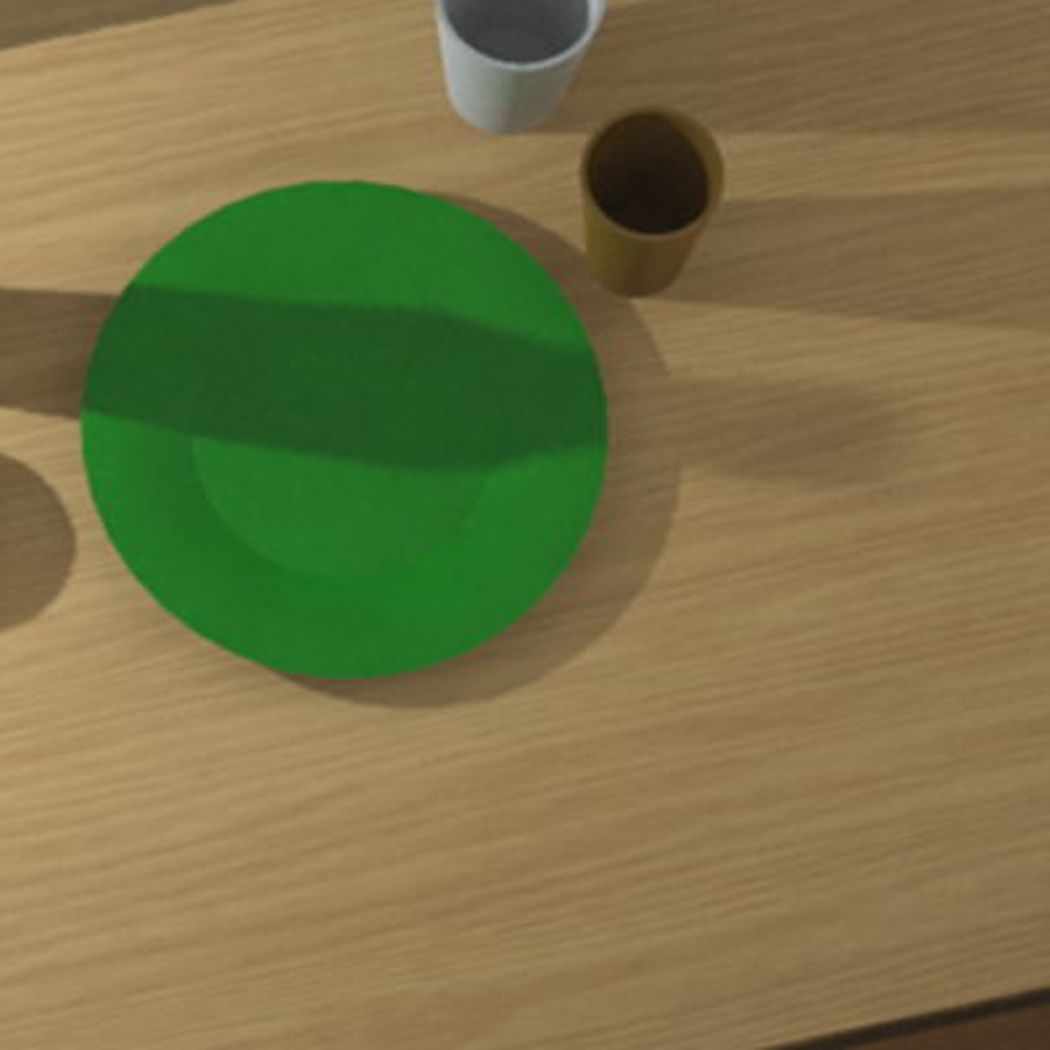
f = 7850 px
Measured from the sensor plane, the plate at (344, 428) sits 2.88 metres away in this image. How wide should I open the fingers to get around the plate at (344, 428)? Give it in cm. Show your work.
Depth = 288.0 cm (as stated)
Edges: (112, 313), (576, 545)
Span in the image = sqrt((576 - 112)**2 + (545 - 313)**2) = 519 px
True span = depth * span in the image / focal length = 288.0 * 519 / 7850 = 19.0 cm
